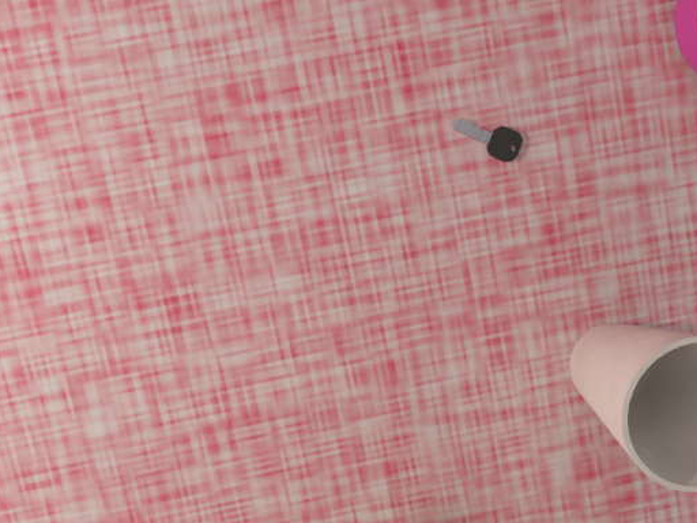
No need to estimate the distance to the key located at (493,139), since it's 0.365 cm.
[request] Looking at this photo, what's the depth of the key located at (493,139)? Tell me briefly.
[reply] It looks closer to 0.365 meters, so I'd double-check that 0.365 cm.
